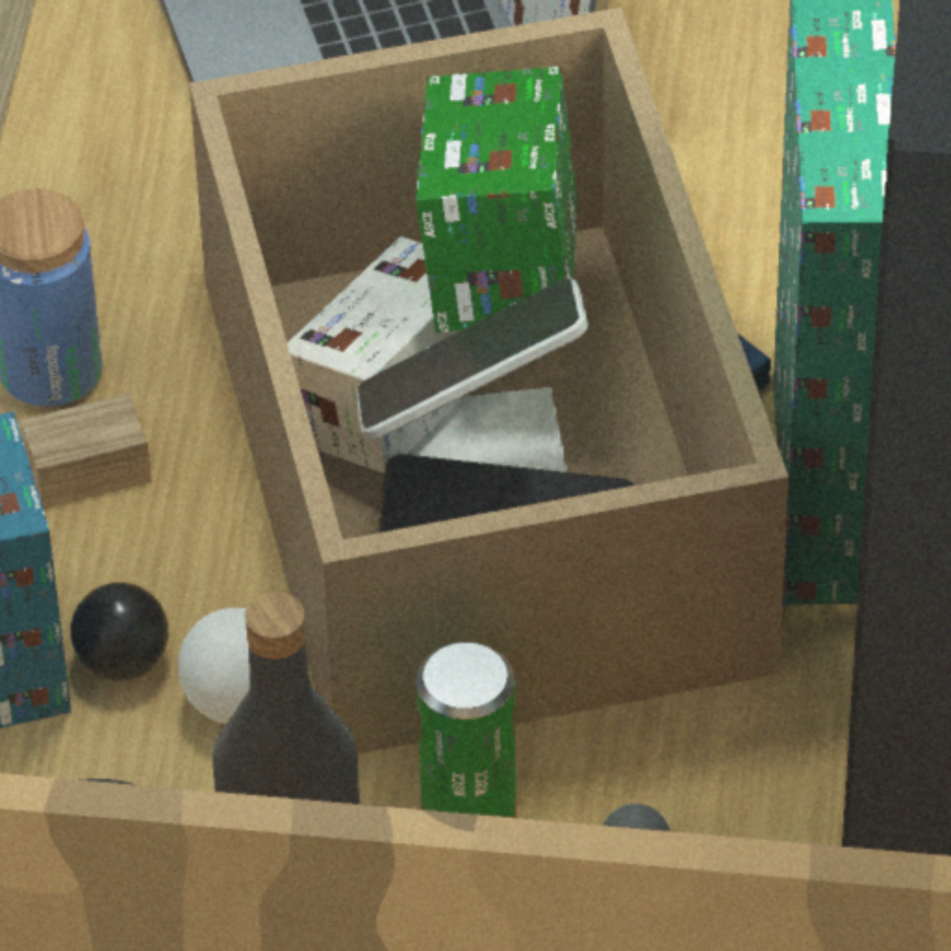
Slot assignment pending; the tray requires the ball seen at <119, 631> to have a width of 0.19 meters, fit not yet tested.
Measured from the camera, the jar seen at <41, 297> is 3.07 meters away.
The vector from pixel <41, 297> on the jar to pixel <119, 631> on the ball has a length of 0.22 meters.
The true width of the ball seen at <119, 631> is 0.05 meters.
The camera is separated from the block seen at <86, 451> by 3.08 meters.
